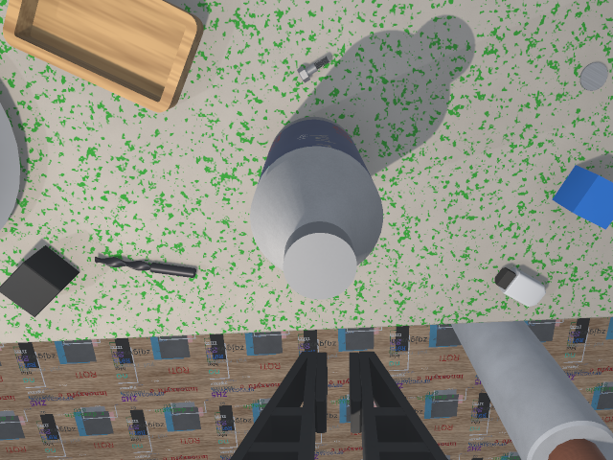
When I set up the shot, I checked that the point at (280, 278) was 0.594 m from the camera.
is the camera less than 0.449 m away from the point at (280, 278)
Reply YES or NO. NO
